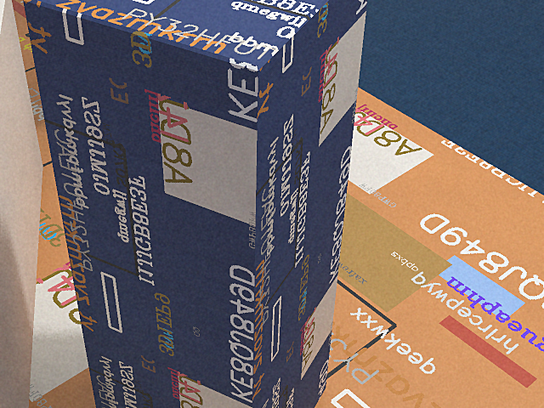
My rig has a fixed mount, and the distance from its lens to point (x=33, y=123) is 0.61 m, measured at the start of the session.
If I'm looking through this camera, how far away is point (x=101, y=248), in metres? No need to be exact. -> 0.36
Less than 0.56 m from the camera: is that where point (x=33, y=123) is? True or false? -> False.
